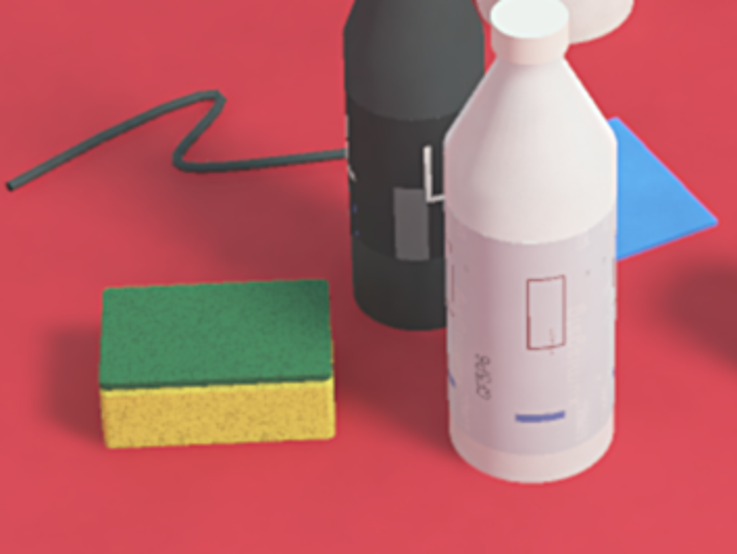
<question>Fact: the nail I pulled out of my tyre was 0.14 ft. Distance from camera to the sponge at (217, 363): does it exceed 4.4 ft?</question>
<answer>Yes.</answer>
